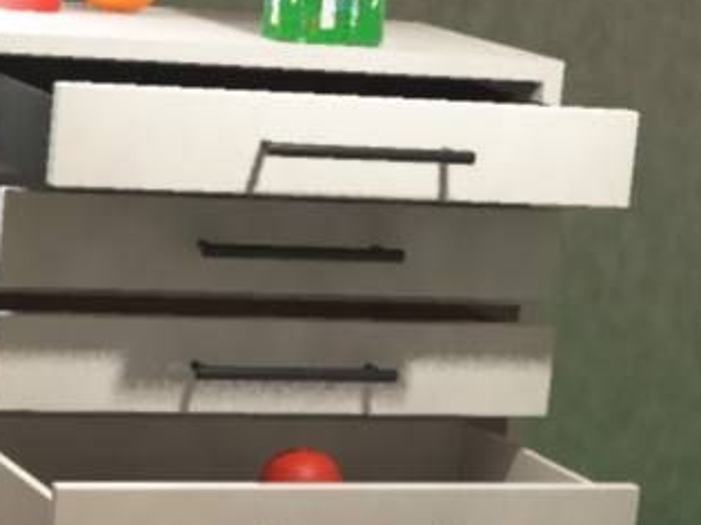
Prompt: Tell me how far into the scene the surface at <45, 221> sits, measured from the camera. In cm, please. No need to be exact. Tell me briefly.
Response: About 256 centimetres.

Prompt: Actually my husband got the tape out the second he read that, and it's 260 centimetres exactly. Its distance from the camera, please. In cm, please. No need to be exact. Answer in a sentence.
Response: It's 260 centimetres, as stated.

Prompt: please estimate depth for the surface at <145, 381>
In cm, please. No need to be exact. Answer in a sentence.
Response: The depth is 265 centimetres.

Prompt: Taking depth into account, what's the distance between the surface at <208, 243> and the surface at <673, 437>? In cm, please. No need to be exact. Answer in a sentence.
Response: It comes to 467 centimetres.

